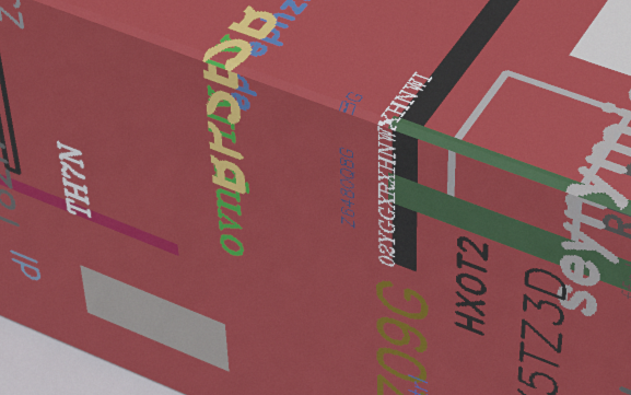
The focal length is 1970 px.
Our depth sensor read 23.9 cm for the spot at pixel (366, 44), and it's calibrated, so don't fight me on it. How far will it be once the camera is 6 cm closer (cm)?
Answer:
17.9 cm.
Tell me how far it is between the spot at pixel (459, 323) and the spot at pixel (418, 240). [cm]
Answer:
About 1.3 cm.
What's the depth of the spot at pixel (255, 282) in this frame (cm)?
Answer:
About 26.3 cm.
